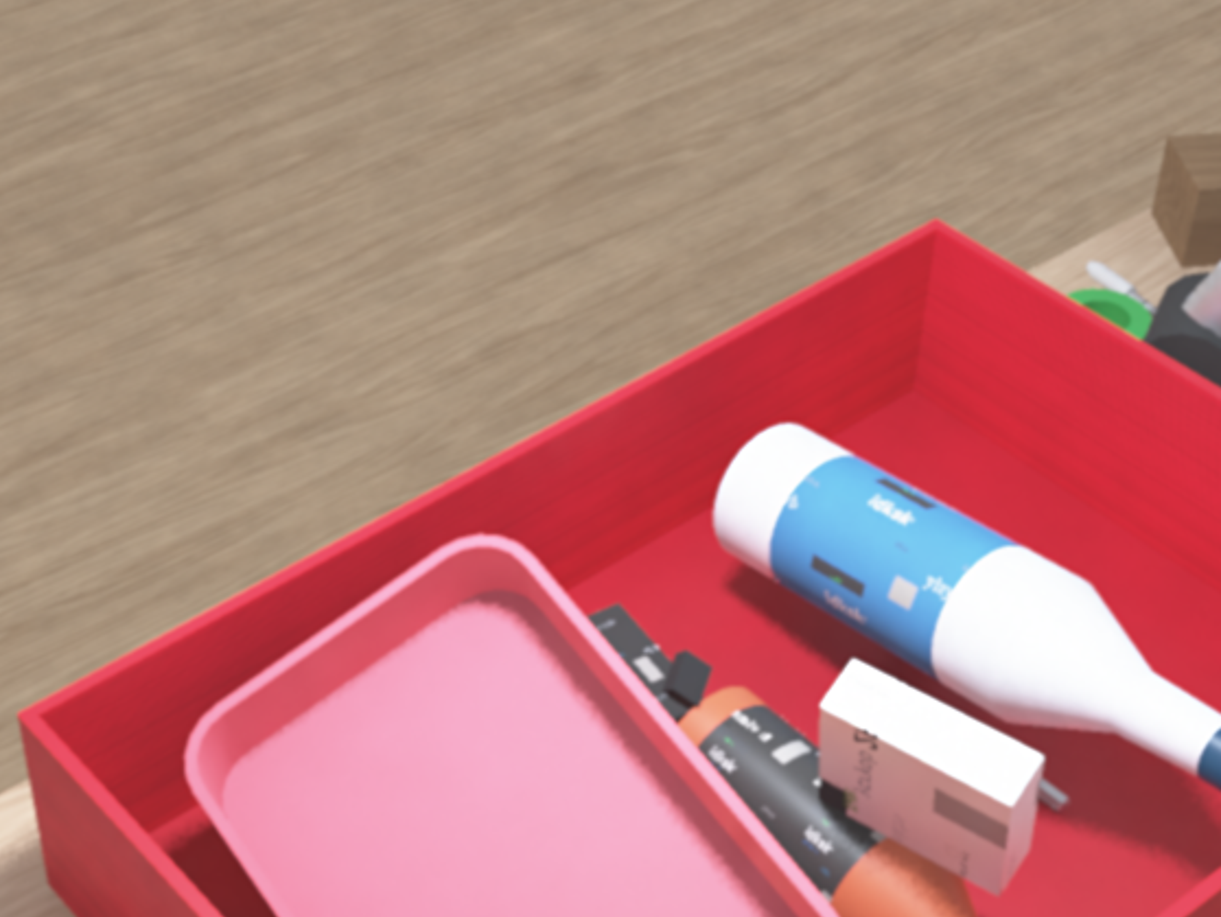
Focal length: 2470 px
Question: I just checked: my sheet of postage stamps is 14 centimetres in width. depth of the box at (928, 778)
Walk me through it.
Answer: Actual size ~ 10.0 cm
Edges: (821, 724), (1032, 832)
Size in pixels = sqrt((1032 - 821)**2 + (832 - 724)**2) = 237 px
Distance from the camera = focal length * actual size / size in pixels = 2470 * 10.0 / 237 = 104.2 cm
